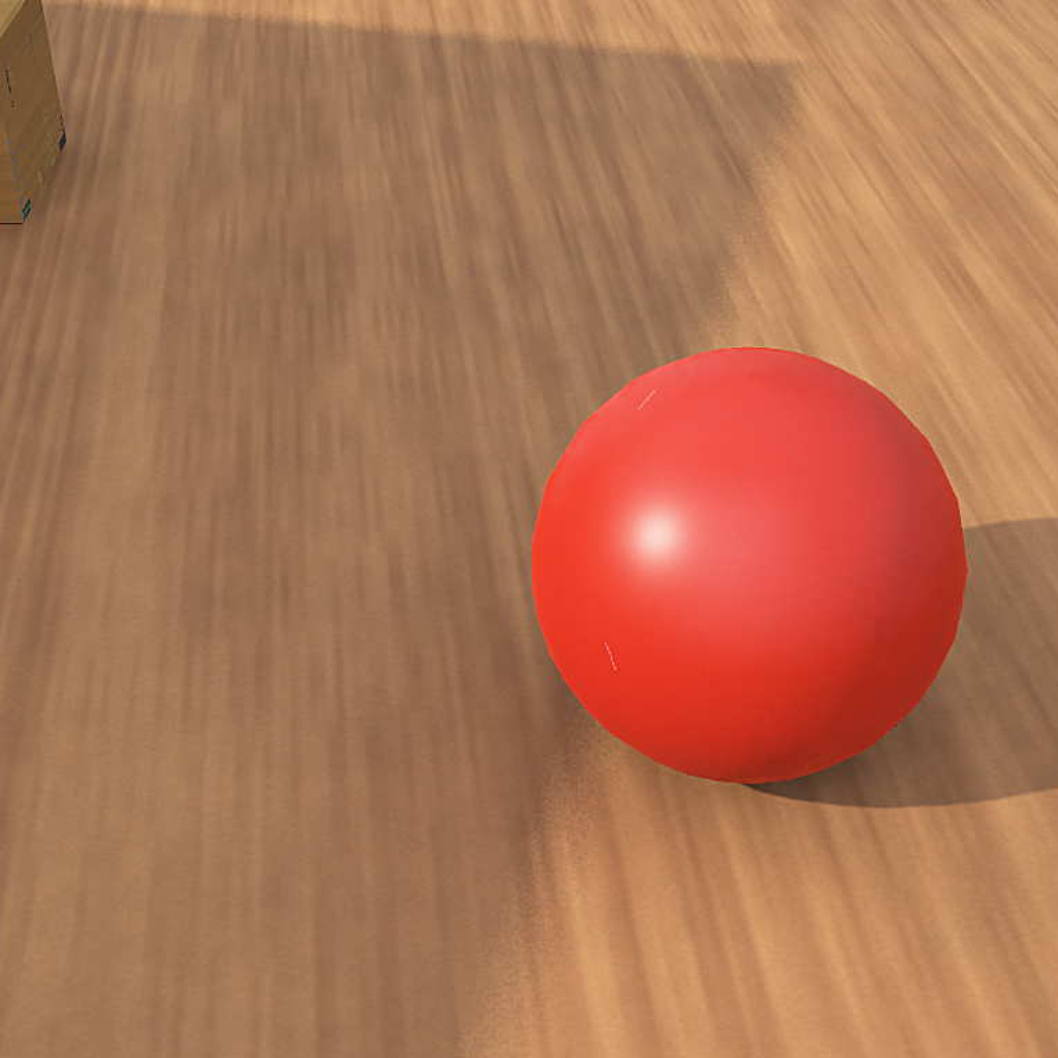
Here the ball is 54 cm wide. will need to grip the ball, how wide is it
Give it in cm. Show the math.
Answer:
54 cm can't be right, so I'll go by the picture.
Distance from the camera: about 22.3 cm
Edges: (565, 451), (934, 678)
Size in the image = sqrt((934 - 565)^2 + (678 - 451)^2) = 433 px
Focal length: about 1780 px
Actual size = distance from the camera * size in the image / focal length = 22.3 * 433 / 1780 = 5.4 cm
